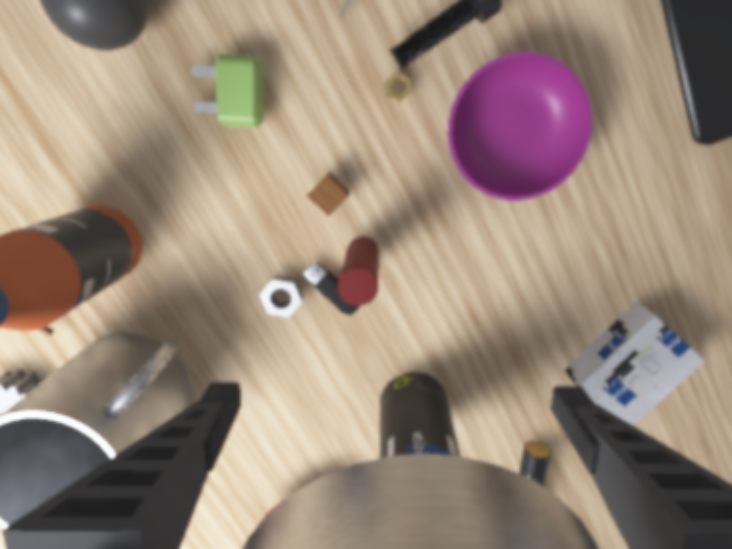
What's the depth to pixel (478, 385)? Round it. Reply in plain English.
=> In camera coordinates, pixel (478, 385) has a depth of 0.39 m.
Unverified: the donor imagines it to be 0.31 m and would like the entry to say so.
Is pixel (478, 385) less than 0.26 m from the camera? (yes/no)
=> no
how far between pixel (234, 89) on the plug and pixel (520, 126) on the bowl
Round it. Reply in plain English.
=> In the real scene, pixel (234, 89) on the plug and pixel (520, 126) on the bowl are separated by 0.19 m, point to point.
